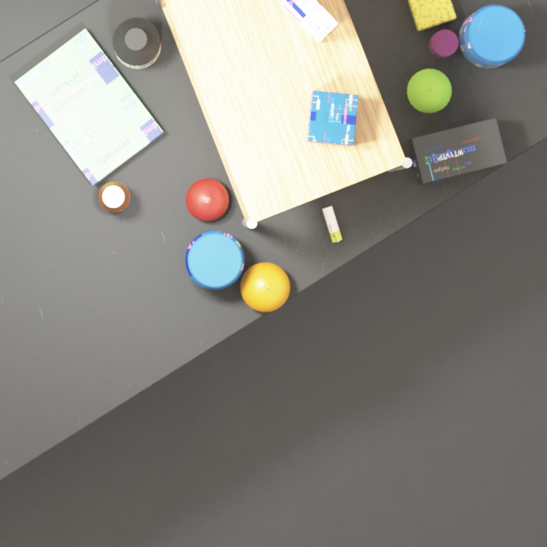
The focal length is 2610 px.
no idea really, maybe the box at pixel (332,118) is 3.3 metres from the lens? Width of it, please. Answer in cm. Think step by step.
Depth ≈ 334.6 cm
Edge pixels: (308, 116), (356, 120)
Size in pixels = √((356 - 308)² + (120 - 116)²) = 48 px
True size = depth · size in pixels / focal length = 334.6 · 48 / 2610 = 6.2 cm
